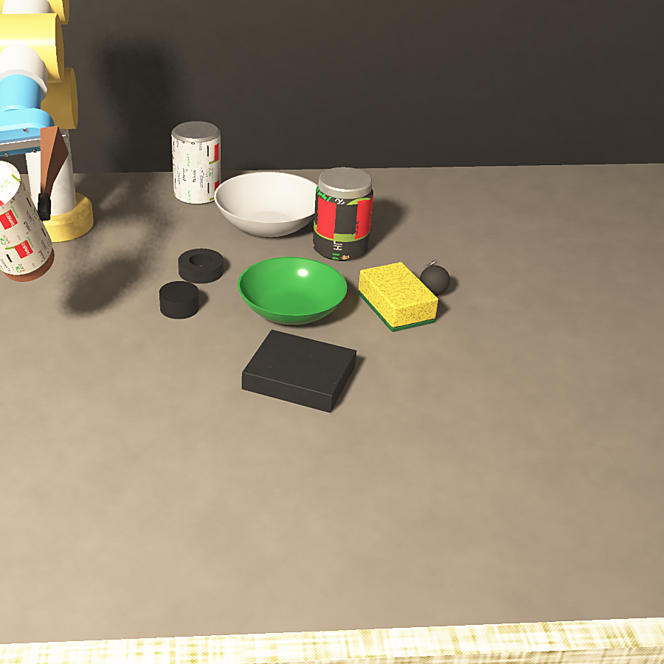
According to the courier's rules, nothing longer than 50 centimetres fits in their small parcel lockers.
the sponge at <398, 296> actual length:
10 centimetres
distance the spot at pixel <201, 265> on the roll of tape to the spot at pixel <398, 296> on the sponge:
27 centimetres
